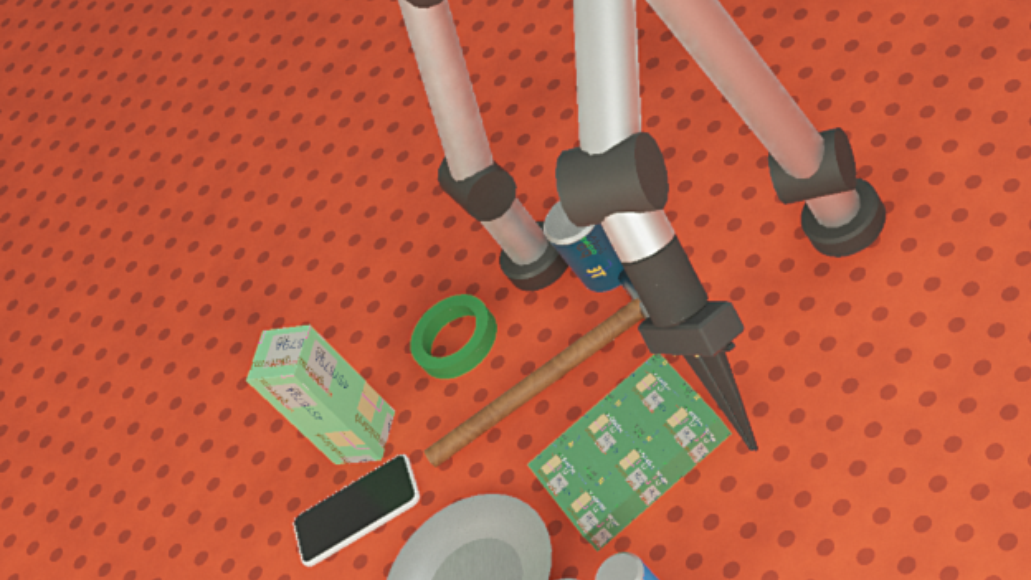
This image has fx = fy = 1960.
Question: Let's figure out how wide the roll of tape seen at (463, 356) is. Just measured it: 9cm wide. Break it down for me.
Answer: Real size = 9.0 cm (as stated)
There's nothing to calculate: the width is 9.0 cm.
